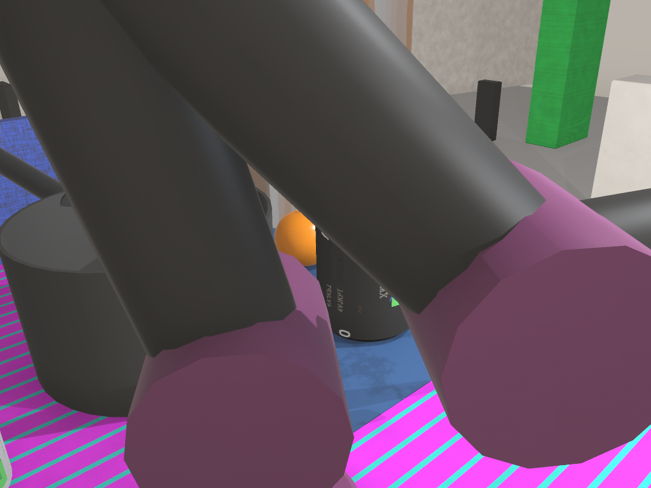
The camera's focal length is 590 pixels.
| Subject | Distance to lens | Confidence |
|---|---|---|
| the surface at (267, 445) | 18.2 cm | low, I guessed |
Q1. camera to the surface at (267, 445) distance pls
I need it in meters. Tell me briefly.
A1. I'd say 0.217 metres.

